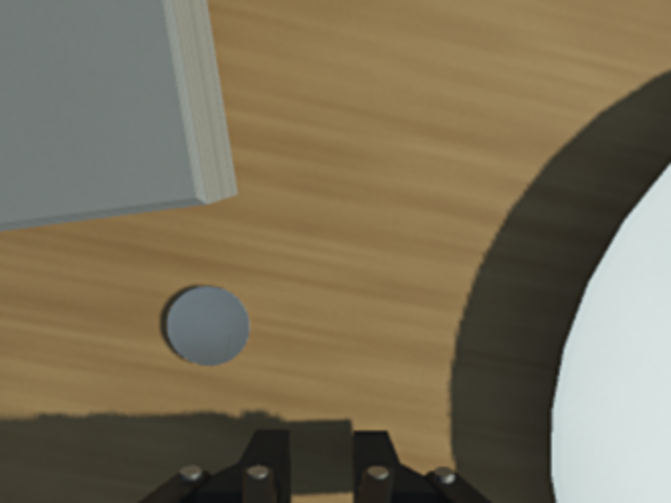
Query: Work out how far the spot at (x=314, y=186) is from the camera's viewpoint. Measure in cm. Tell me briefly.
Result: The depth is 17.3 cm.
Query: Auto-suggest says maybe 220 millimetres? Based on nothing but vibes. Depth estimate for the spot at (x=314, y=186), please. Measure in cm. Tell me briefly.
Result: Estimated at 17.3 cm.
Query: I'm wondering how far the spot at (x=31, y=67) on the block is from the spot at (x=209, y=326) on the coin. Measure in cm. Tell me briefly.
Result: Close to 8 cm.
